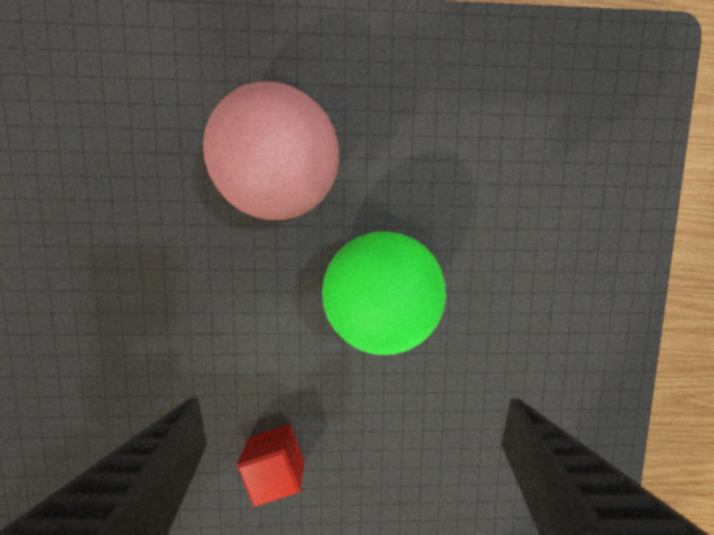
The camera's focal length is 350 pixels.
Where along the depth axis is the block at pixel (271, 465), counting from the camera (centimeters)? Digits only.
17.8
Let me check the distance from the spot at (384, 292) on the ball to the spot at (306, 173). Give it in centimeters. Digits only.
5.5
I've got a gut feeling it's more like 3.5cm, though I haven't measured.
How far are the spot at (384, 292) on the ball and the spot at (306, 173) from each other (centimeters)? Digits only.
5.5
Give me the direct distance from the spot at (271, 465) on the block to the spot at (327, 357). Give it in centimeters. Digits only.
6
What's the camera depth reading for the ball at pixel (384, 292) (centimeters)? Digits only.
13.8
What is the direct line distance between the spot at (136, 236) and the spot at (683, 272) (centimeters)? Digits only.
30.5
